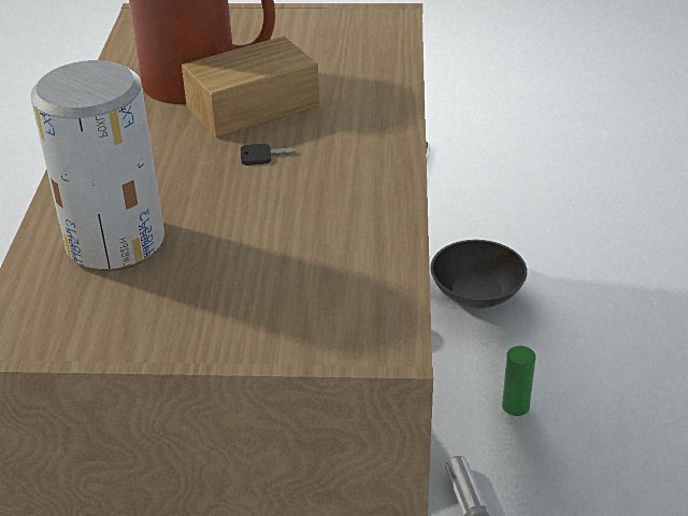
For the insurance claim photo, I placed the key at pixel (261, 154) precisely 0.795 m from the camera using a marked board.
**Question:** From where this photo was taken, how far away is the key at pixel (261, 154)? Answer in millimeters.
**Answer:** 795

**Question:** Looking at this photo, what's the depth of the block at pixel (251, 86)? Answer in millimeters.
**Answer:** 810

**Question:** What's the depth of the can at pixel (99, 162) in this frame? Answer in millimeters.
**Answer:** 642

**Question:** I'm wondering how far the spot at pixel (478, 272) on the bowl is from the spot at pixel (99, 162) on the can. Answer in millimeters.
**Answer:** 601

